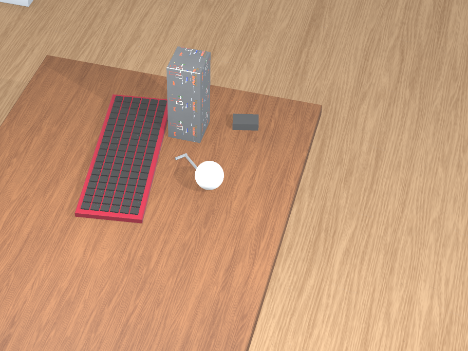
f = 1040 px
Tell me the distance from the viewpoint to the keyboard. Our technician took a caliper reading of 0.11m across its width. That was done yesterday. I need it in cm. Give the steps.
True size = 11.0 cm (from the question)
Opposite edges: (94, 151), (156, 166)
Apparent size = √((156 - 94)² + (166 - 151)²) = 64 px
Distance from the camera = focal length · true size / apparent size = 1040 · 11.0 / 64 = 178.8 cm
